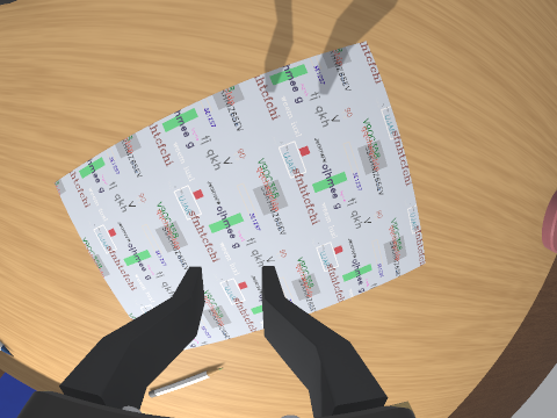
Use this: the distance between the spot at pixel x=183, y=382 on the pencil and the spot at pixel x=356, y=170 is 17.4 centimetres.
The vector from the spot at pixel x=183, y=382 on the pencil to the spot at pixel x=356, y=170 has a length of 17.4 centimetres.
